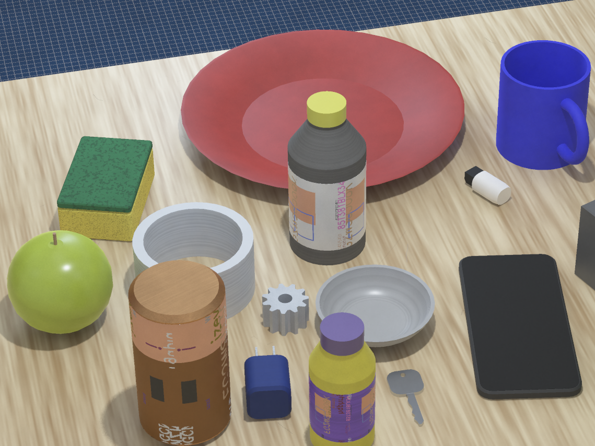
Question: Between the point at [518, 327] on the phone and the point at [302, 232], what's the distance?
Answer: 0.19 metres

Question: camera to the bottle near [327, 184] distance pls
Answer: 1.45 metres

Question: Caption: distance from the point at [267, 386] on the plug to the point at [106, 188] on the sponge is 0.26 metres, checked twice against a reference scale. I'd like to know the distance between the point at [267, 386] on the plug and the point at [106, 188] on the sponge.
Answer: 0.26 metres

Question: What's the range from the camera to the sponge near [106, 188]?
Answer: 1.49 metres

